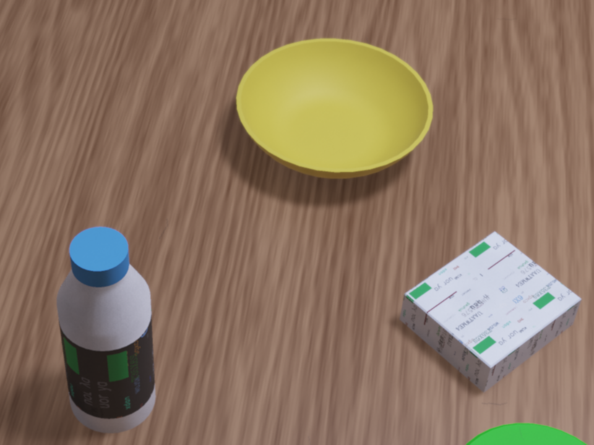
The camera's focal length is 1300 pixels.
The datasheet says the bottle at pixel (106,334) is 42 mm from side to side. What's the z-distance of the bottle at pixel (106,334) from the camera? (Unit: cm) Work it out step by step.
True span ≈ 4.2 cm (from the question)
Edge pixels: (60, 332), (151, 327)
Span in pixels = √((151 − 60)² + (332 − 327)²) = 91 px
Depth = focal length × true span ÷ span in pixels = 1300 × 4.2 ÷ 91 = 60.0 cm
